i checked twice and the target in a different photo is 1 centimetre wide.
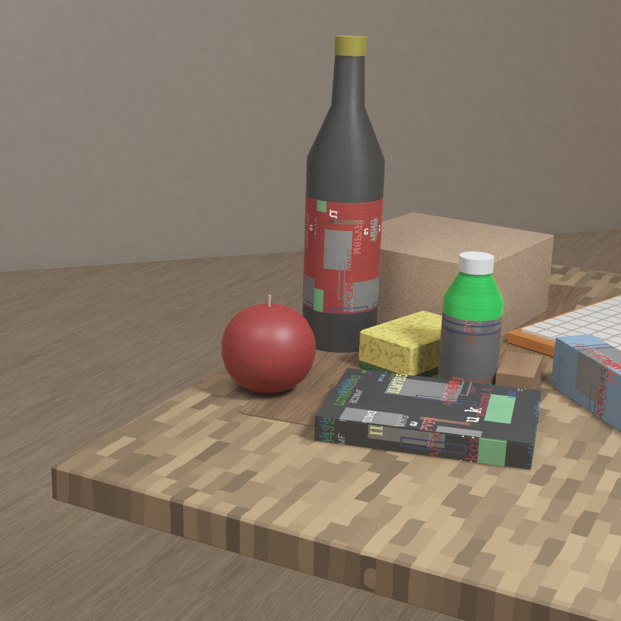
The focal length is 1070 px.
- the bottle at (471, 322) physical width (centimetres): 5
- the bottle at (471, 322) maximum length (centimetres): 11
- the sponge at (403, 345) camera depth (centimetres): 97
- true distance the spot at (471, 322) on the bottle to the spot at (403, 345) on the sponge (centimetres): 8
